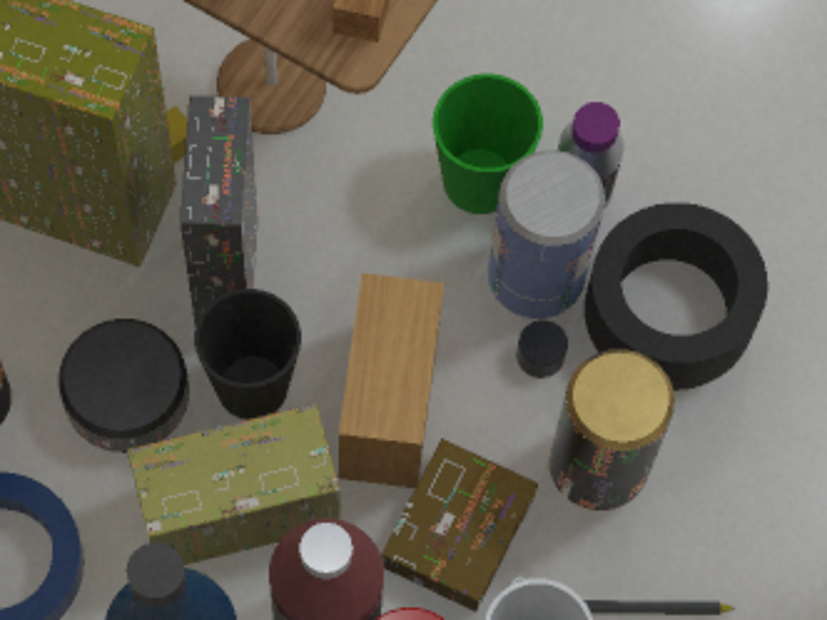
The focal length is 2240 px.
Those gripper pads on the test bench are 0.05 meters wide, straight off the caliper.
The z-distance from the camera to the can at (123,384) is 1.47 meters.
